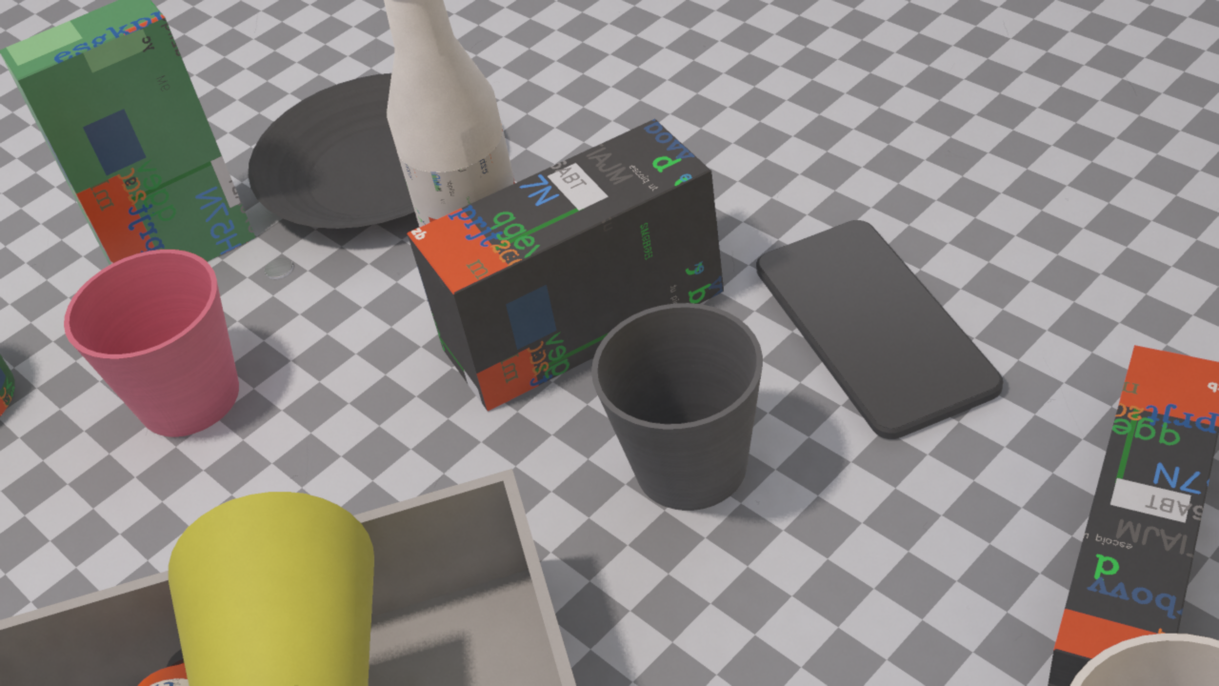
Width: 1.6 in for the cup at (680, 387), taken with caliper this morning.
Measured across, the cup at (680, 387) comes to 1.6 in.
